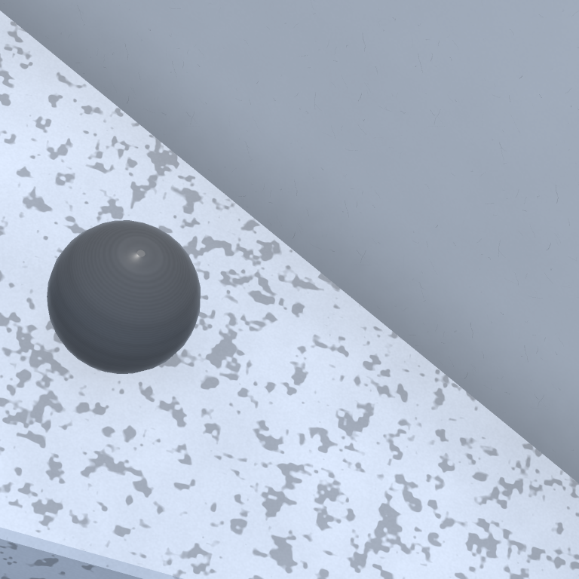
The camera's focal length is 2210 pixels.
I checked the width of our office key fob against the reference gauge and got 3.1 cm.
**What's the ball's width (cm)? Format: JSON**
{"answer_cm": 3.9}

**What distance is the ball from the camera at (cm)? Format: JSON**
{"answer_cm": 55.3}

